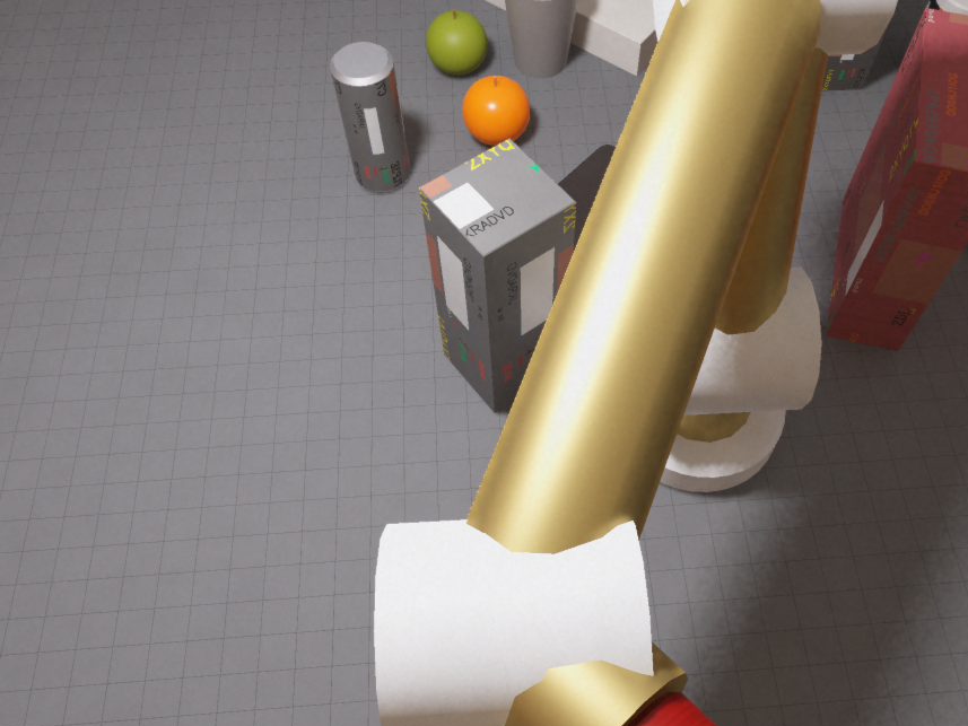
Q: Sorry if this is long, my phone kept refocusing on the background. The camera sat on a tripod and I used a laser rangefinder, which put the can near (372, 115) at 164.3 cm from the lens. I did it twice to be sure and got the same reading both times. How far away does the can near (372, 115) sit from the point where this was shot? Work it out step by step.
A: Depth ≈ 164.3 cm (as stated)
No estimate is needed, so the answer is 164.3 cm.
